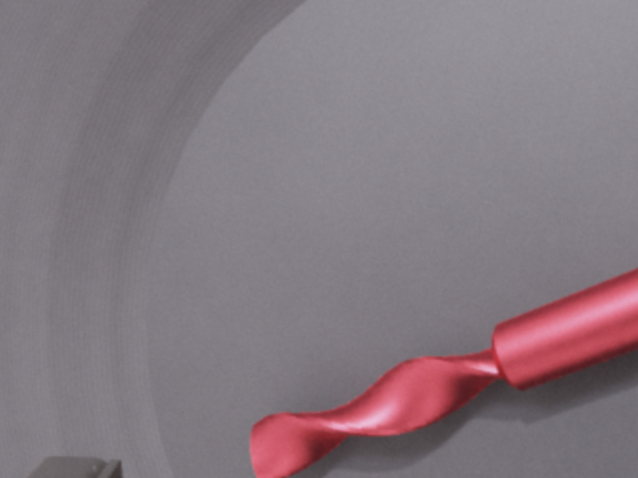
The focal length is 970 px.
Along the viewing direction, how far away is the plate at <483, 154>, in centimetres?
14.3 cm
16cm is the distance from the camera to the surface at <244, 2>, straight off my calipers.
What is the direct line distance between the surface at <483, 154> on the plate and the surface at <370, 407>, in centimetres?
4.1 cm
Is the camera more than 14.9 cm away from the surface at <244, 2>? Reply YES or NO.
YES
